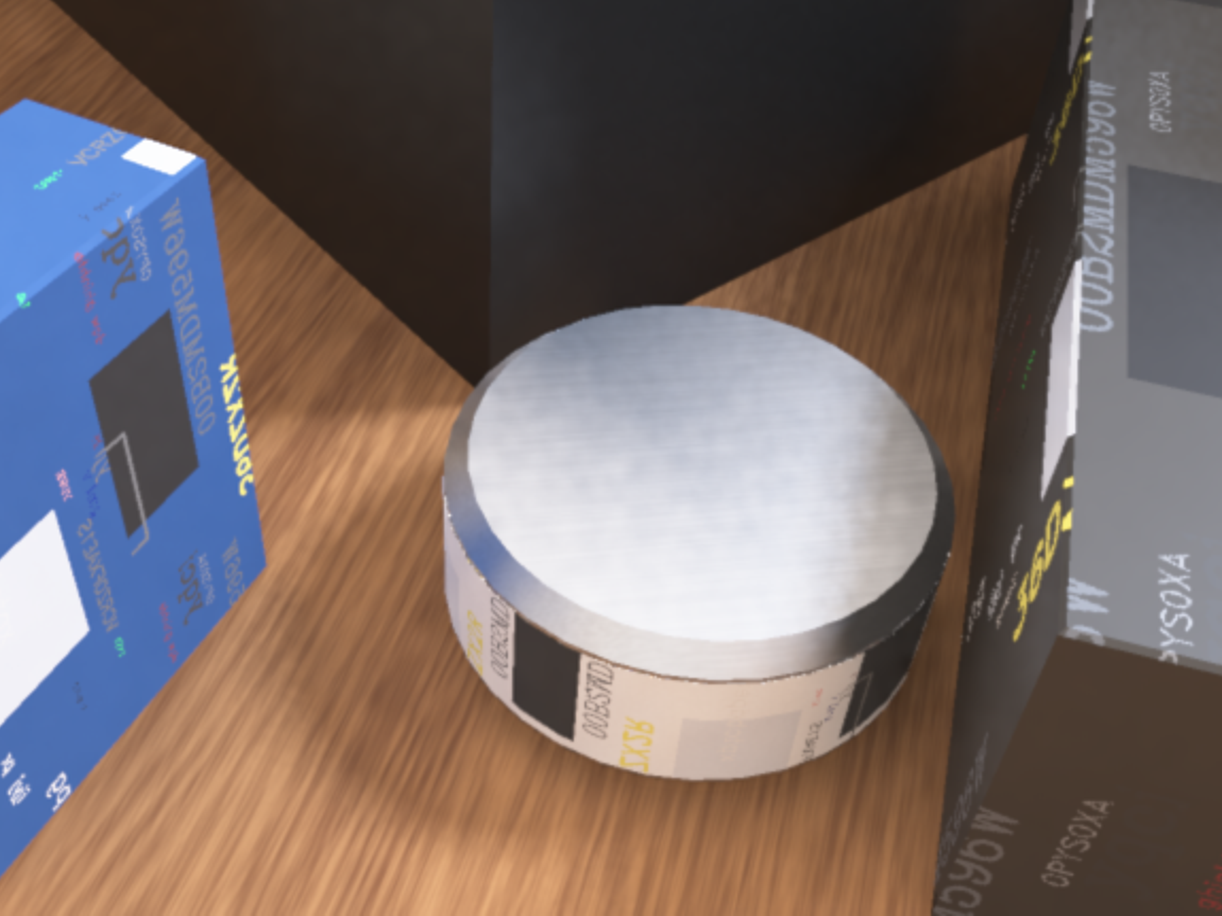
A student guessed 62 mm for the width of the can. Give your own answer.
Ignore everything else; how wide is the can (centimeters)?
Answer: 8.1 cm
